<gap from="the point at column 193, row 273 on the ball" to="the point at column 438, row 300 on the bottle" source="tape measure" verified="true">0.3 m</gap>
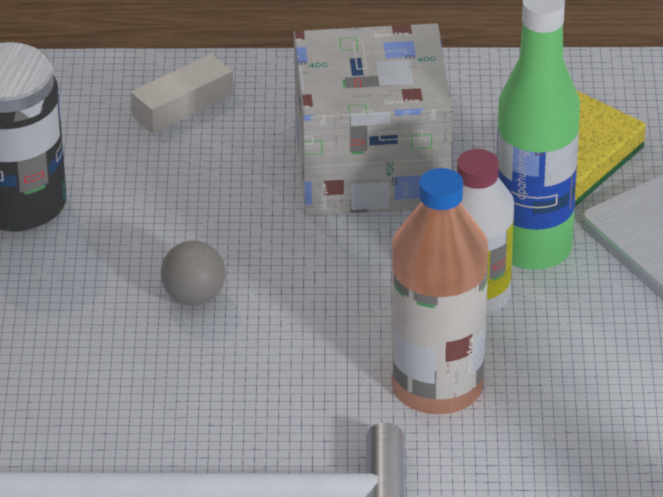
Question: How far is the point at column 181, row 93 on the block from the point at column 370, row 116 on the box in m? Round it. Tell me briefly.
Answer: 0.3 m

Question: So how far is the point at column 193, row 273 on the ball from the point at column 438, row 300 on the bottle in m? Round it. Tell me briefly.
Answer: It's 0.3 m.

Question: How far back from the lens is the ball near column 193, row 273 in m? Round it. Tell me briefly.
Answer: The depth is 3.4 m.

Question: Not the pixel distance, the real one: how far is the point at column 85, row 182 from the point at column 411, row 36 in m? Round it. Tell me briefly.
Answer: It comes to 0.4 m.

